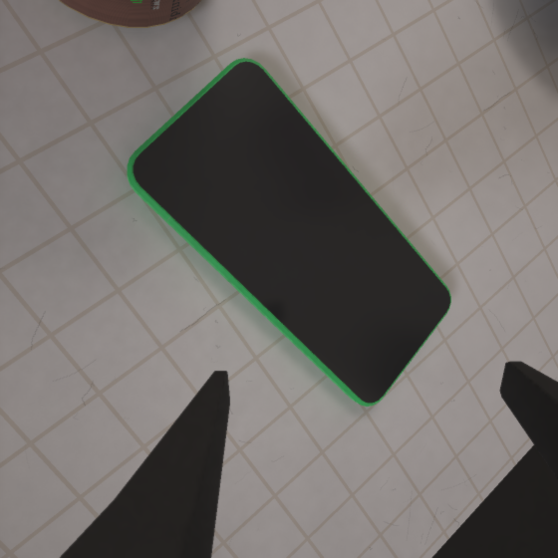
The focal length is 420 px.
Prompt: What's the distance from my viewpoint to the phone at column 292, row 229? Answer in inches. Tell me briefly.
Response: About 6.6 inches.

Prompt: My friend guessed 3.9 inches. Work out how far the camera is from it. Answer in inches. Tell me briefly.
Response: Its depth is about 6.6 inches.

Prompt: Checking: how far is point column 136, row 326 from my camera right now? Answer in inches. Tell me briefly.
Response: 6.2 inches or so.

